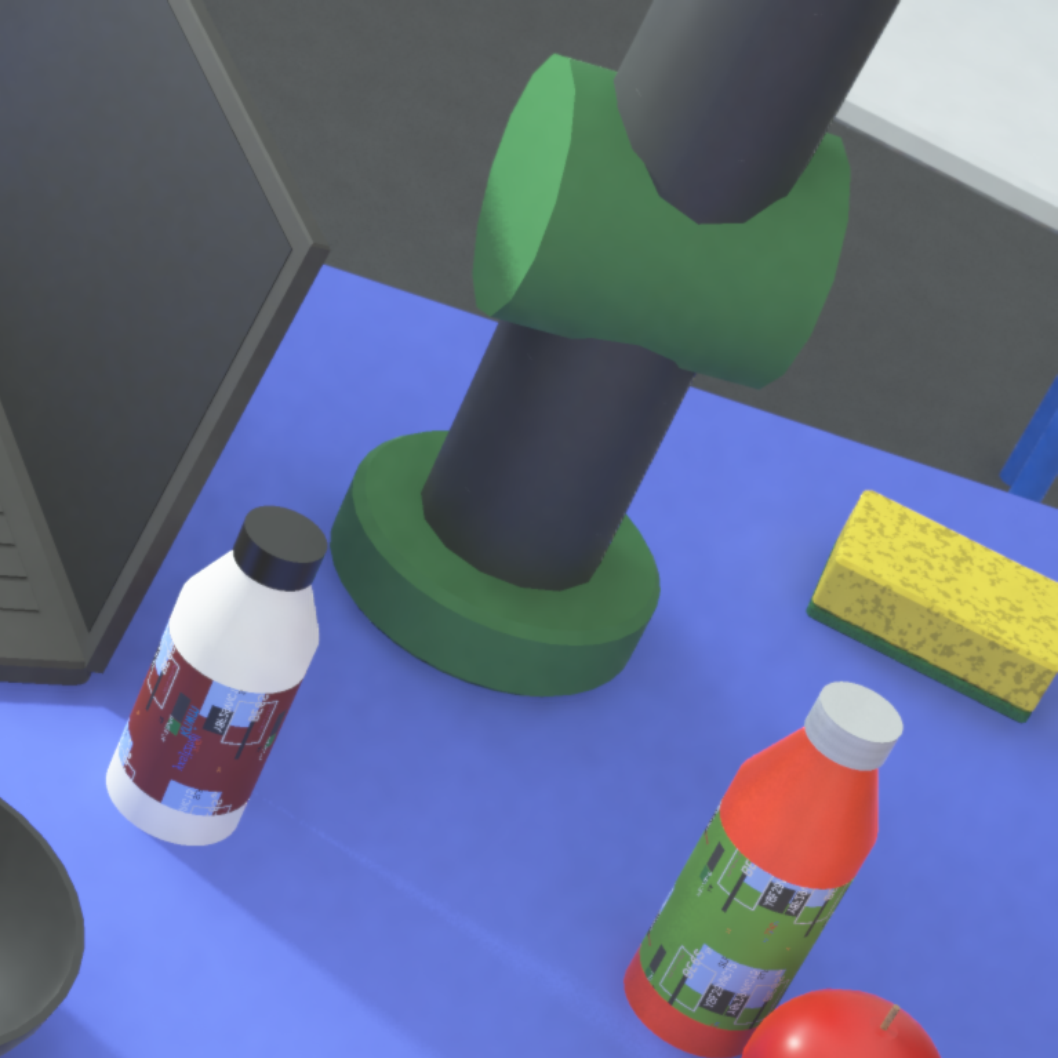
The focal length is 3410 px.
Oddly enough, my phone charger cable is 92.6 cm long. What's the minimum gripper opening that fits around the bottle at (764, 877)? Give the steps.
Distance ~ 117.5 cm
Edge pixels: (705, 830), (836, 904)
Span in the image = sqrt((836 - 705)**2 + (904 - 830)**2) = 150 px
Physical span = distance * span in the image / focal length = 117.5 * 150 / 3410 = 5.2 cm
